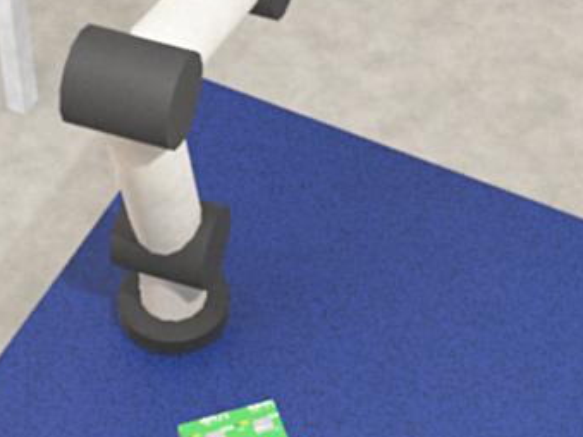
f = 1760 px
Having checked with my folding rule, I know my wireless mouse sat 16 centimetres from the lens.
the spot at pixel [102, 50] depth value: 165 centimetres.
